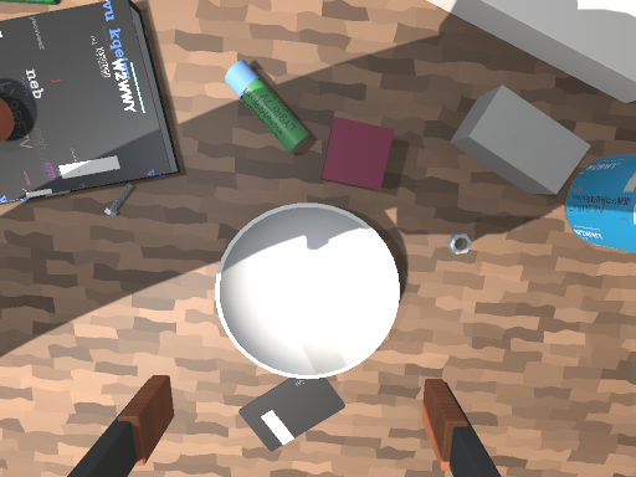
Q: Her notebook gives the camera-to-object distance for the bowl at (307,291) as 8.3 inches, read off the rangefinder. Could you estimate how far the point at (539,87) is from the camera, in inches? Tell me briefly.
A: The depth at the point at (539,87) is 7.6 inches.
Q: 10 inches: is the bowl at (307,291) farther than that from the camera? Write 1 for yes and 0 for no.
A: 0
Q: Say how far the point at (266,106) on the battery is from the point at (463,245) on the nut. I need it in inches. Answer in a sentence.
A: The Euclidean distance from the point at (266,106) on the battery to the point at (463,245) on the nut measures 6.1 inches.
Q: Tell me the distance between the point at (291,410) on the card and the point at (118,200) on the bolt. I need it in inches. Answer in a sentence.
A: The distance from the point at (291,410) on the card to the point at (118,200) on the bolt is 7.4 inches.
